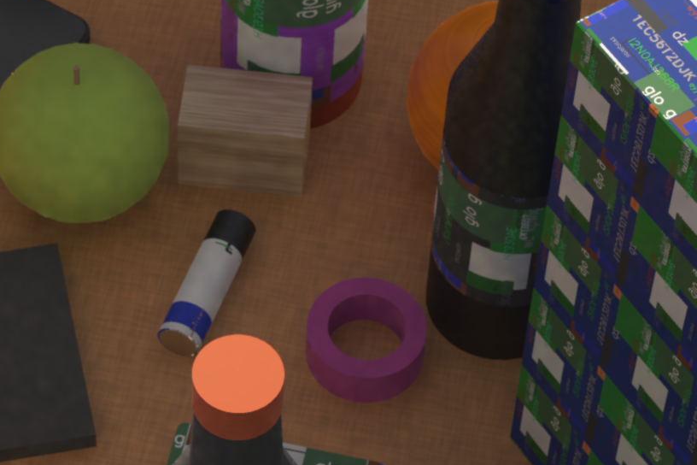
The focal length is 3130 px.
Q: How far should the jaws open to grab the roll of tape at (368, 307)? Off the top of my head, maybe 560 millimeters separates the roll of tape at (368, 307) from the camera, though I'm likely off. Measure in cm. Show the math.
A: Depth ≈ 127.4 cm
Edge pixels: (306, 335), (424, 344)
Apparent span = sqrt((424 - 306)^2 + (344 - 335)^2) = 118 px
Real span = depth * apparent span / focal length = 127.4 * 118 / 3130 = 4.8 cm
